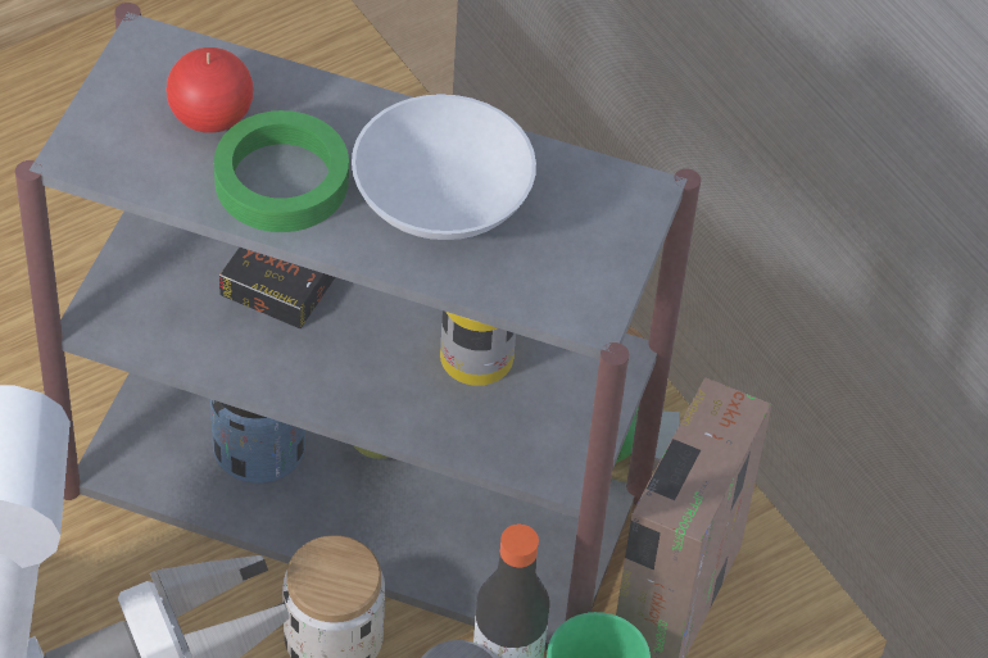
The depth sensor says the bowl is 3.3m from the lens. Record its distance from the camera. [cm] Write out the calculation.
Distance from the camera ≈ 330.0 cm, as given
Answer: 330.0 cm
